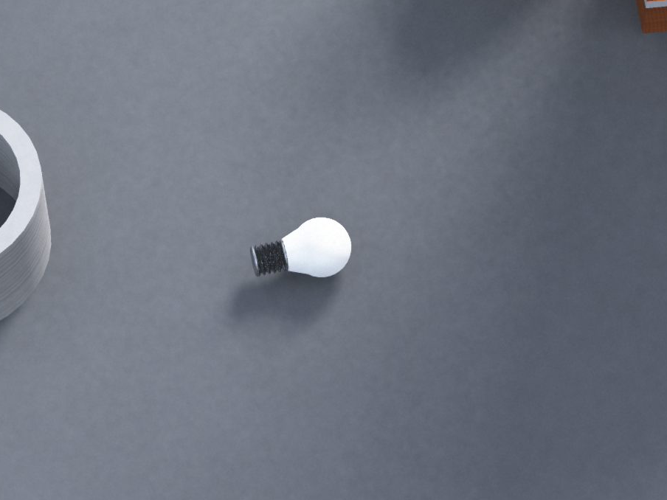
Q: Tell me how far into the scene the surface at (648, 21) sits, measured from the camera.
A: 1.37 m.
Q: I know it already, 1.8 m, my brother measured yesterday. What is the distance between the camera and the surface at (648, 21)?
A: 1.8 m.
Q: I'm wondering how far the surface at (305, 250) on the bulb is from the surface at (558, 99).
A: 0.19 m.
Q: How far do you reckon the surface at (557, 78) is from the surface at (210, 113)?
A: 0.21 m.
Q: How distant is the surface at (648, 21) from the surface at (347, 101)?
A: 0.19 m.
